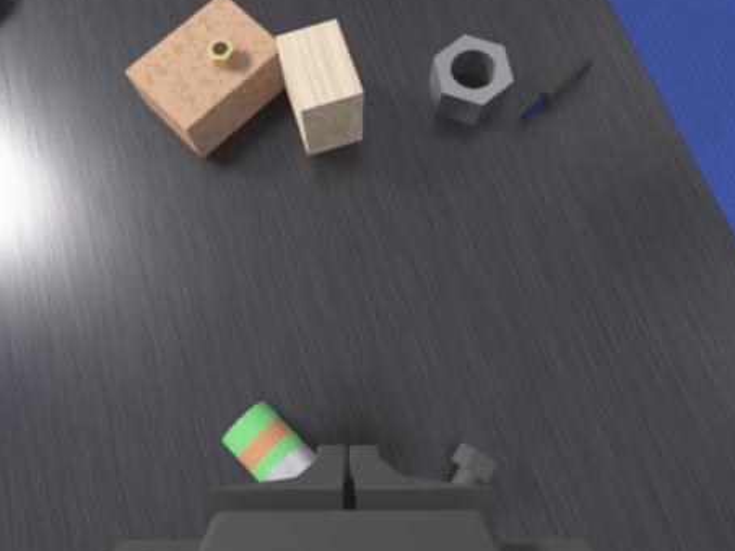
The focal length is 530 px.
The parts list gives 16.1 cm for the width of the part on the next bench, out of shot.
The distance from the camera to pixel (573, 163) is 29.8 cm.
